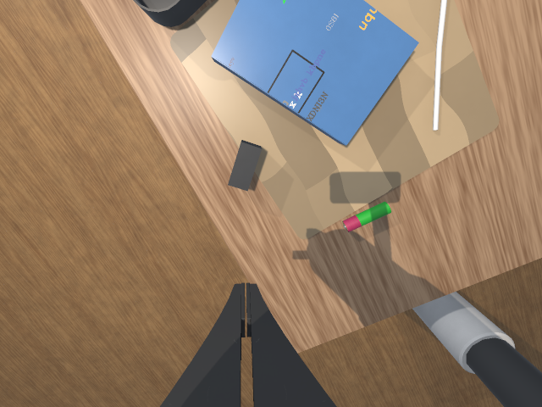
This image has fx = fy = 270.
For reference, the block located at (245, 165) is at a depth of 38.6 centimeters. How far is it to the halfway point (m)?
That comes to 0.193 m.
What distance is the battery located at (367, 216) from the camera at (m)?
The scene depth at the battery located at (367, 216) is 0.447 m.
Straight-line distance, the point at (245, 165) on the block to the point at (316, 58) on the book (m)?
A string stretched from the point at (245, 165) on the block to the point at (316, 58) on the book would measure 0.167 m.
